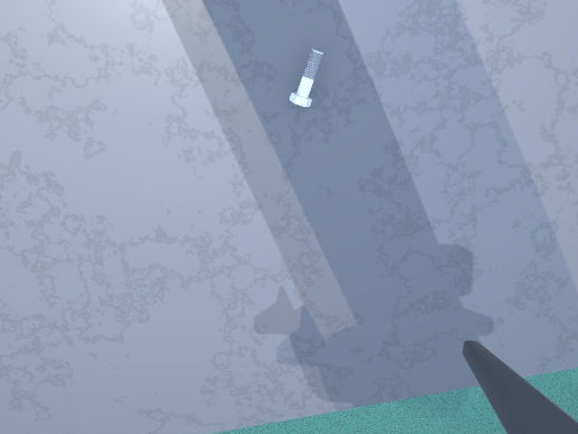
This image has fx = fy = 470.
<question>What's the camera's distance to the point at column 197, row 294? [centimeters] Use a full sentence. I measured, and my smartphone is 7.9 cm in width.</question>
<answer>The camera depth at the point at column 197, row 294 is 45.8 cm.</answer>
